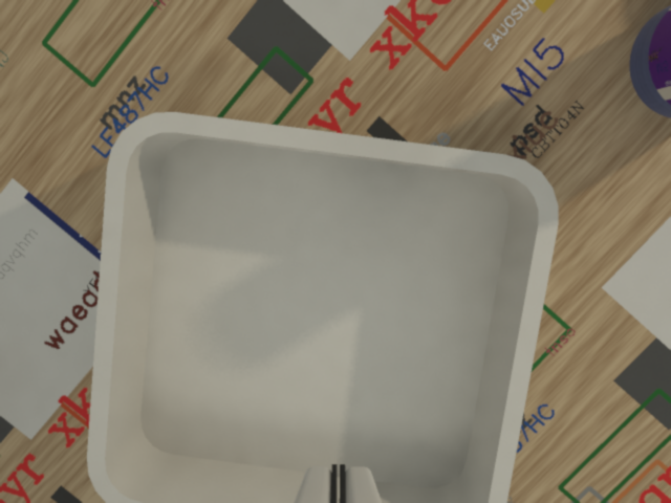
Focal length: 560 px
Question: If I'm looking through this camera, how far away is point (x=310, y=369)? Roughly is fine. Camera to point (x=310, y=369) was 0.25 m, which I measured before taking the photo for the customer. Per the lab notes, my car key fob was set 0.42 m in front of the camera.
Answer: The depth of point (x=310, y=369) is 0.25 m.

